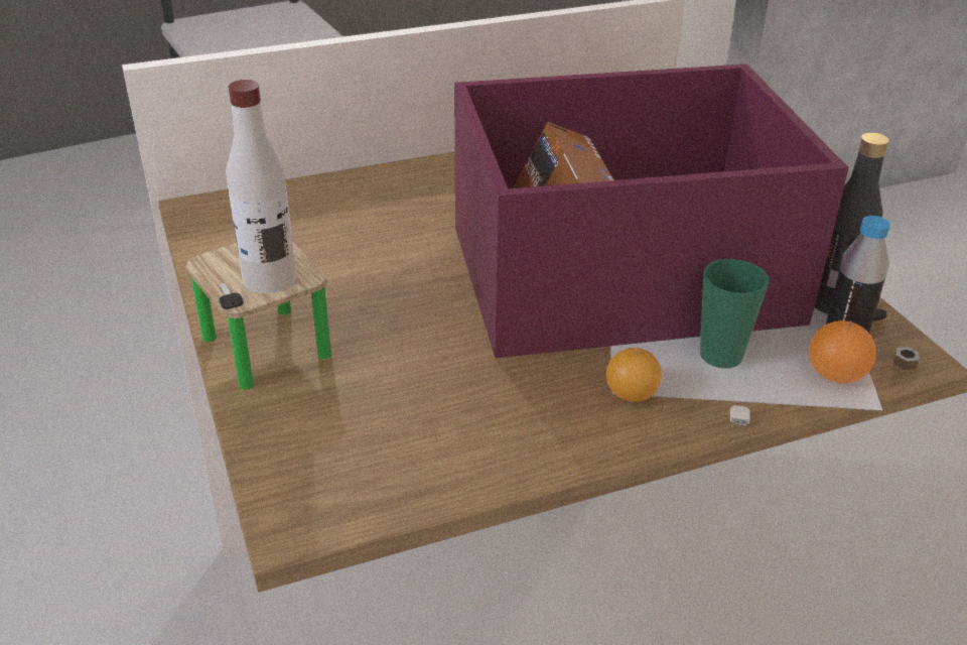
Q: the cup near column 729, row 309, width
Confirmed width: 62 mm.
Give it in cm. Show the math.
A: True span = 6.2 cm (as stated)
No estimate is needed, so the answer is 6.2 cm.
